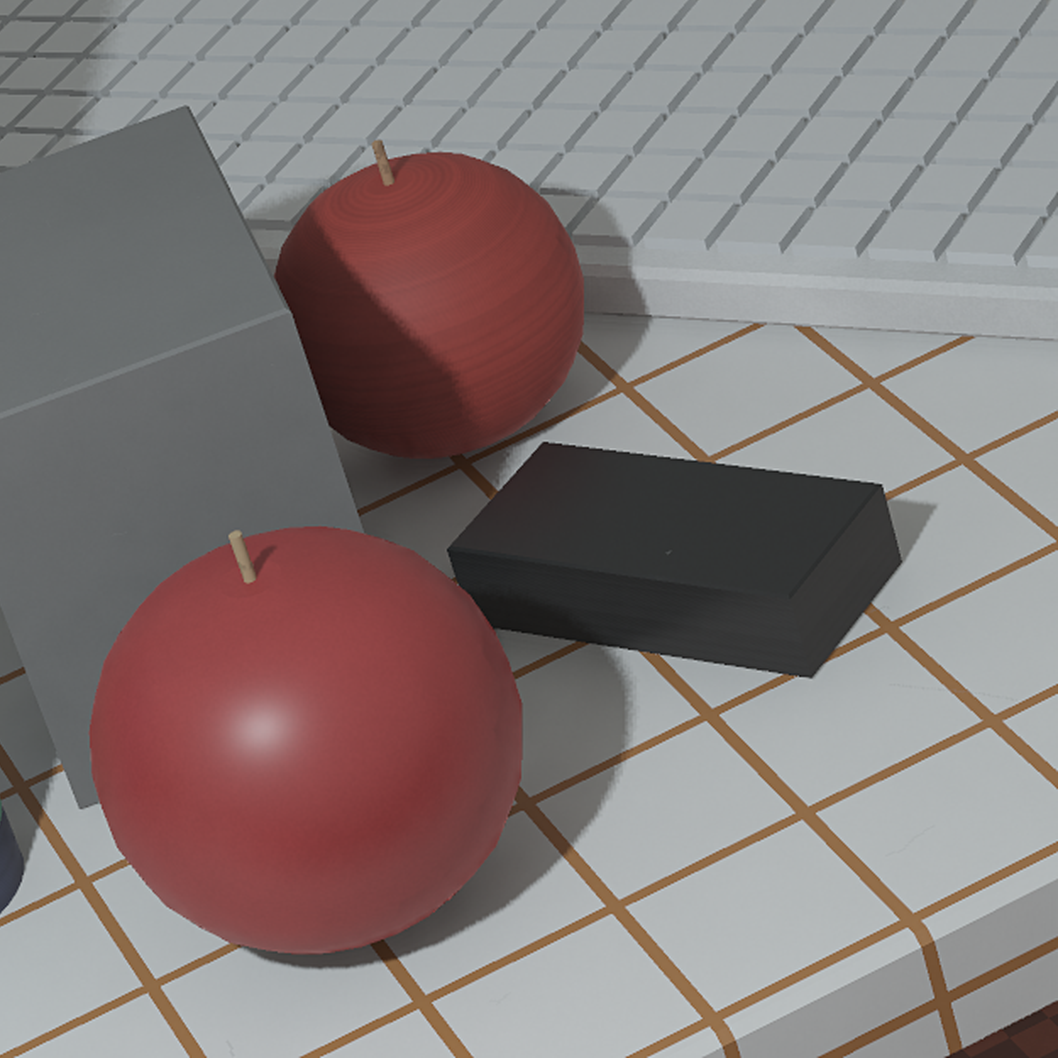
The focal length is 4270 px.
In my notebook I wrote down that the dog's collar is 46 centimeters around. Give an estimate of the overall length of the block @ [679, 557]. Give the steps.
Distance from the camera ~ 87.5 cm
Edge pixels: (463, 533), (883, 585)
Span in the image = sqrt((883 - 463)**2 + (585 - 533)**2) = 423 px
Physical span = distance from the camera * span in the image / focal length = 87.5 * 423 / 4270 = 8.7 cm
